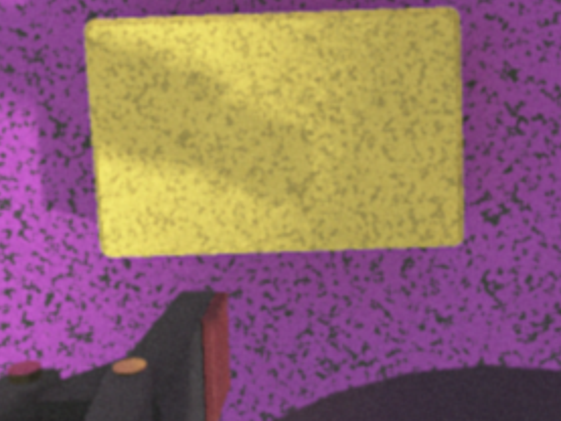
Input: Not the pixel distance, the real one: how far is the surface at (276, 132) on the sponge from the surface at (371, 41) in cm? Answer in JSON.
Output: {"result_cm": 3.7}
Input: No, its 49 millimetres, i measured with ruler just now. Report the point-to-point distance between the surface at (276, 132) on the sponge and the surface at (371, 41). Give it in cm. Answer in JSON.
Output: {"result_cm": 4.9}
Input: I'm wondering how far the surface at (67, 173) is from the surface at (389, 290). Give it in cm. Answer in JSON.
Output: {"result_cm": 14.7}
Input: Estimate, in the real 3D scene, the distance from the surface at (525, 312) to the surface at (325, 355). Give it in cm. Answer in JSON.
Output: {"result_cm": 8.9}
